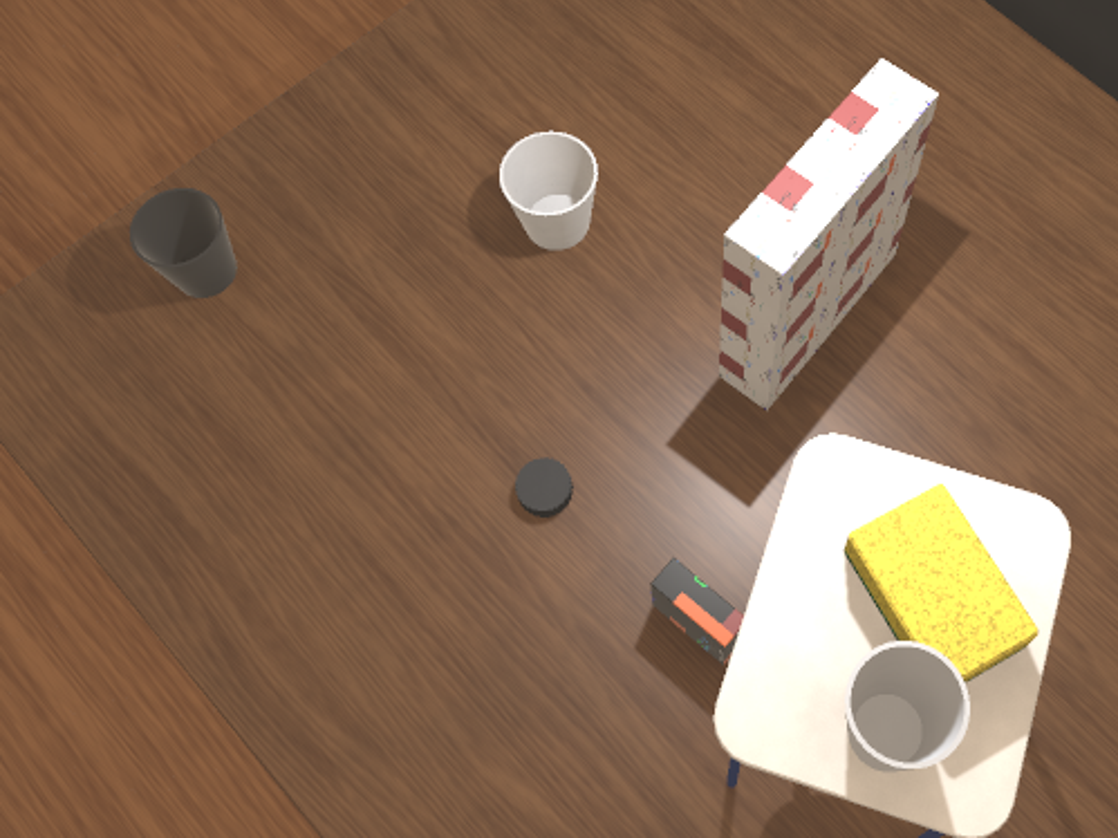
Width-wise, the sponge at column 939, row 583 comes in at 7.5 cm.
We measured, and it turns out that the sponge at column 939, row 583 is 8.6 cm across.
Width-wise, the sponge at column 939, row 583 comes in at 8.6 cm.
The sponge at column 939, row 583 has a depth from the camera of 97.5 cm.
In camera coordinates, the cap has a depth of 136.2 cm.
